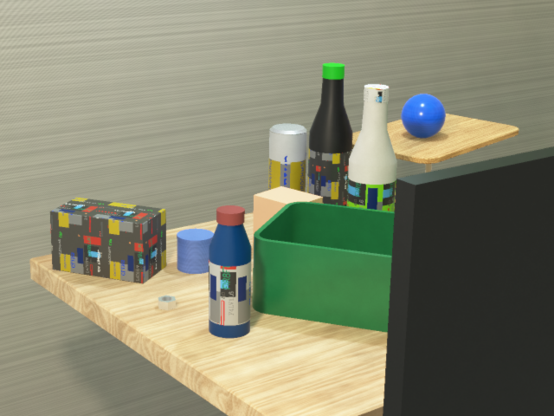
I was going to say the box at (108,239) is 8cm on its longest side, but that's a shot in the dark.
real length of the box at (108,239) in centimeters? ~14cm
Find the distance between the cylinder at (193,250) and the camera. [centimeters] ~134cm
